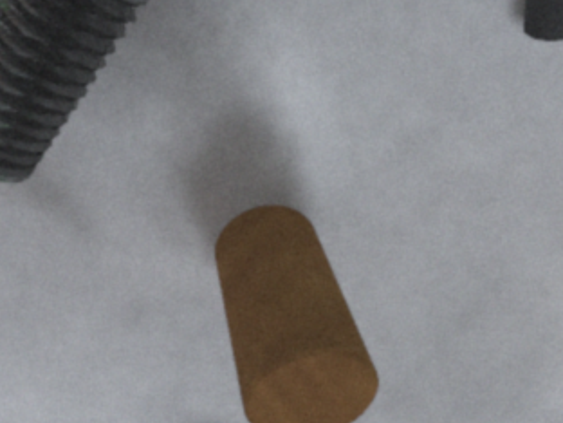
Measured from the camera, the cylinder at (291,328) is 116 millimeters away.
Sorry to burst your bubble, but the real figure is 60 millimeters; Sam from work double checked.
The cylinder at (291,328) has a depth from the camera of 60 millimeters.
